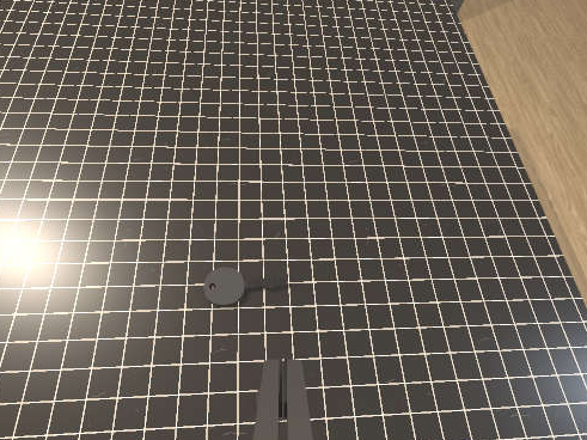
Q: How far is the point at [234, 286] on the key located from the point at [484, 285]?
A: 17 cm.
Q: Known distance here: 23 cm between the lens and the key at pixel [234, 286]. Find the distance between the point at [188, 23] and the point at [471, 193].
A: 30 cm.
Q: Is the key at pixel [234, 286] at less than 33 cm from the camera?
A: Yep.
